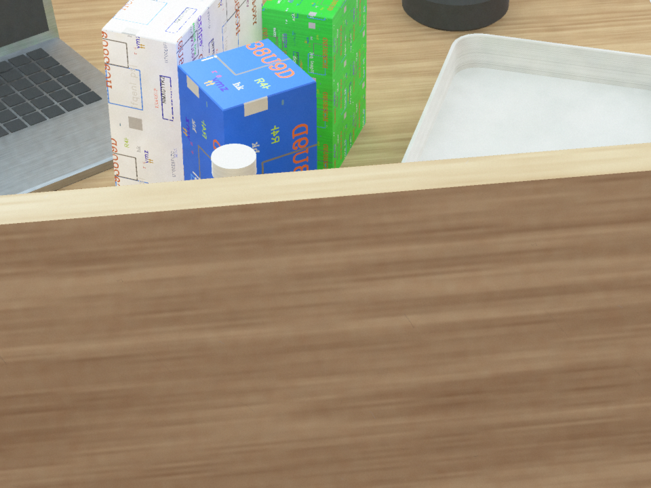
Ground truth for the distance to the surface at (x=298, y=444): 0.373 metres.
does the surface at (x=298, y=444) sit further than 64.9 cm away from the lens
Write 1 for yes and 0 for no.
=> 0
